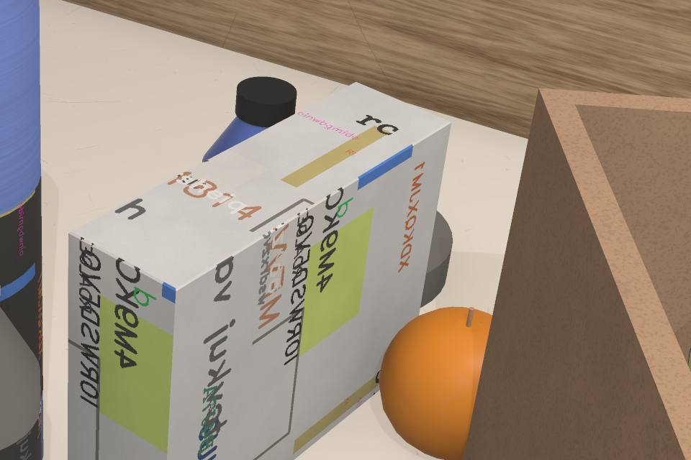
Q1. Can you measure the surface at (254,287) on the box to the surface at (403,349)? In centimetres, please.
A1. about 11.5 centimetres

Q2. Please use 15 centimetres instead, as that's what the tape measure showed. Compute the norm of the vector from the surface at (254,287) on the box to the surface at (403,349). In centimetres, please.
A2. 15 centimetres

